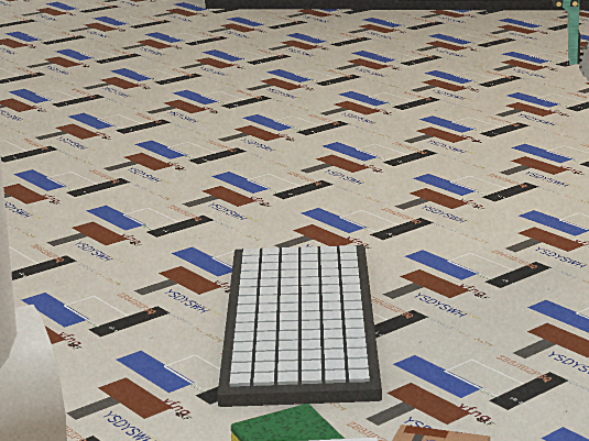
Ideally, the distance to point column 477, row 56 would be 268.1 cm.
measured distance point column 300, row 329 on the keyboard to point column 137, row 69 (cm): 98.2
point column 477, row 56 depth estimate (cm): 209
